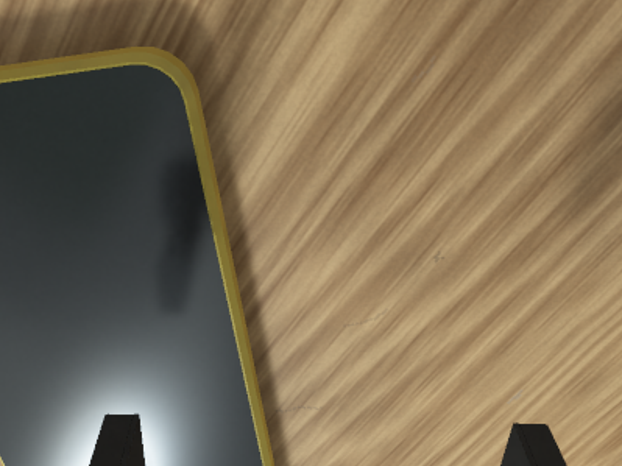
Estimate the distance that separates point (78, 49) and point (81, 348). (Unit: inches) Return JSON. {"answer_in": 2.8}
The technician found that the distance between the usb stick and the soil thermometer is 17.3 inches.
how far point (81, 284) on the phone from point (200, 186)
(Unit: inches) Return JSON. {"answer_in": 1.5}
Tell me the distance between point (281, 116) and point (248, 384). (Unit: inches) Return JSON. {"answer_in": 2.7}
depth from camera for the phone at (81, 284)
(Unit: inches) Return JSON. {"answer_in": 5.5}
